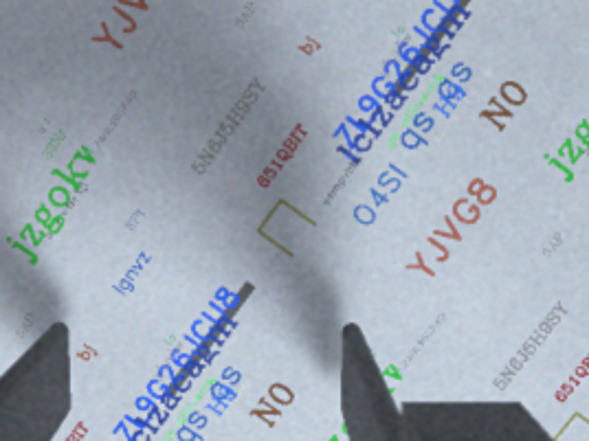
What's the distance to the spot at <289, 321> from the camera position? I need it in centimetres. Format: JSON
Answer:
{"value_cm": 13.3}
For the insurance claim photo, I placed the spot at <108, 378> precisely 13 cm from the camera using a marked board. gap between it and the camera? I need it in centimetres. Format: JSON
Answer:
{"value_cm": 13}
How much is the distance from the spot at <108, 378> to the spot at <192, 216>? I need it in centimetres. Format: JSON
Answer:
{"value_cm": 3.6}
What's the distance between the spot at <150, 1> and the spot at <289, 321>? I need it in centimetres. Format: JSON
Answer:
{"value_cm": 6.6}
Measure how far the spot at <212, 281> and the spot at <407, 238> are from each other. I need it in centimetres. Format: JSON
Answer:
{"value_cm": 3.8}
